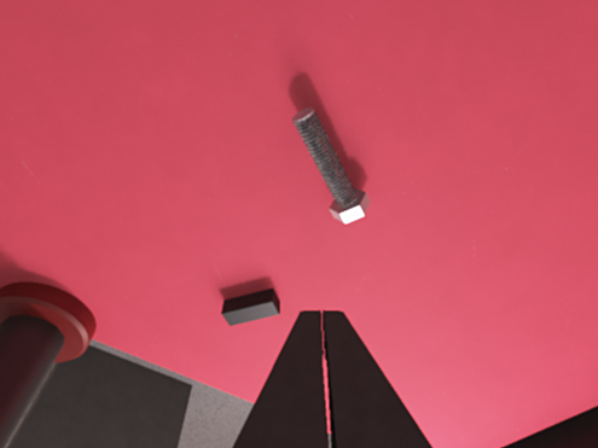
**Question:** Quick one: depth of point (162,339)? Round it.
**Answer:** About 0.37m from the camera.

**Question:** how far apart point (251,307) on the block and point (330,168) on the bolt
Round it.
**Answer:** roughly 0.15m

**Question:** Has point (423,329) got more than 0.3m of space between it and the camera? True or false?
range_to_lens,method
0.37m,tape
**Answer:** true

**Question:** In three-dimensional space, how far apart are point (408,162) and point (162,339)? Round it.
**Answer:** It comes to 0.29m.

